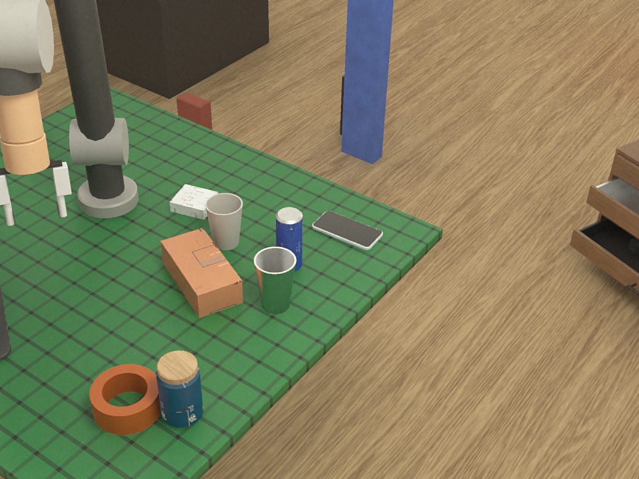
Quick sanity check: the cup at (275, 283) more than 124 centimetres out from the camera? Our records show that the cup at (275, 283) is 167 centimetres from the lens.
yep

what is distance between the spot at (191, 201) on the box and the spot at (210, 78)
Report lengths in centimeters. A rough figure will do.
239 centimetres

